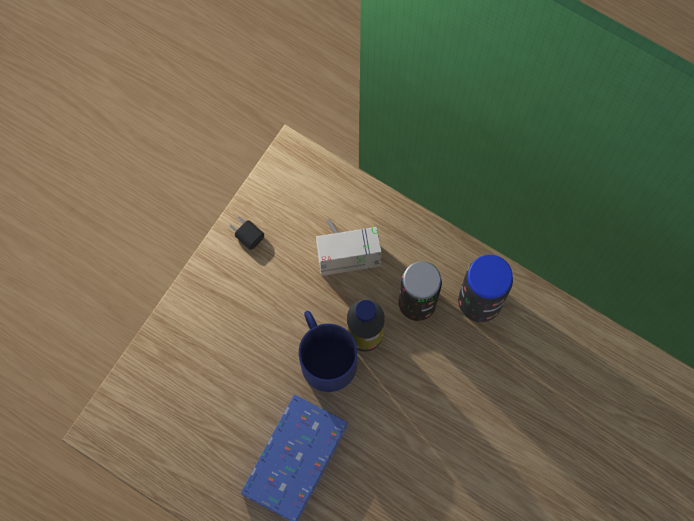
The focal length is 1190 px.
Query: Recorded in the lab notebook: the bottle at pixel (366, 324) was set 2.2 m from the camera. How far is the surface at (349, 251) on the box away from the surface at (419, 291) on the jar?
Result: The straight-line distance between the surface at (349, 251) on the box and the surface at (419, 291) on the jar is 0.18 m.
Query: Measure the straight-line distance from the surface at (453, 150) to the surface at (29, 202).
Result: Measured point to point, the surface at (453, 150) and the surface at (29, 202) are 1.41 m apart.
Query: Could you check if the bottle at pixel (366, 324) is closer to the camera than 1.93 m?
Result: No
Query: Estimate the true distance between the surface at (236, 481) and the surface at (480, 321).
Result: The distance from the surface at (236, 481) to the surface at (480, 321) is 0.57 m.
